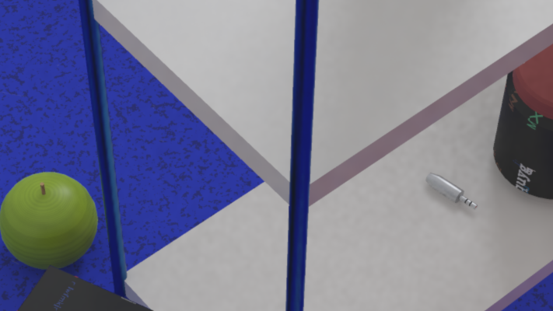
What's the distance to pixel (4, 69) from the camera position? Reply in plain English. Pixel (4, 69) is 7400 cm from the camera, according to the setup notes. It looks closer to 114 cm, so I'd double-check that 7400 cm.
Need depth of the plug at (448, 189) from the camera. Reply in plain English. 104.2 cm, roughly.
